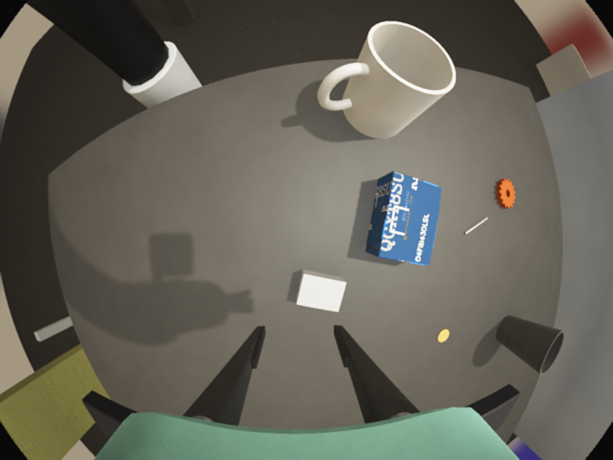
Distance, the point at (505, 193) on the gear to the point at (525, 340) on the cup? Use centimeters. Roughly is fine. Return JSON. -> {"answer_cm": 22}
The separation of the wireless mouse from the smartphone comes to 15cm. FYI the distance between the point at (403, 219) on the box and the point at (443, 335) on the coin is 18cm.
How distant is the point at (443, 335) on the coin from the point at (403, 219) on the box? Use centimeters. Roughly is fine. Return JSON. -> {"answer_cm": 18}
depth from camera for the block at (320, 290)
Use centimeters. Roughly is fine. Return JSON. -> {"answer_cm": 20}
